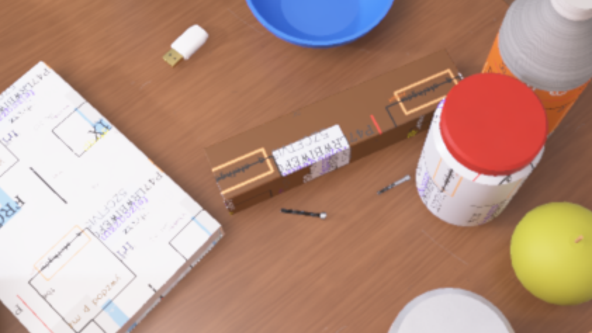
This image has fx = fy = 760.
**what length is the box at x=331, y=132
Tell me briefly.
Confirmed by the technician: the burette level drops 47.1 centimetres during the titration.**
Approximately 19.6 centimetres.

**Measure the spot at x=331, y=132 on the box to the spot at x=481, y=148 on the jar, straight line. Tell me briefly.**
About 12.9 centimetres.

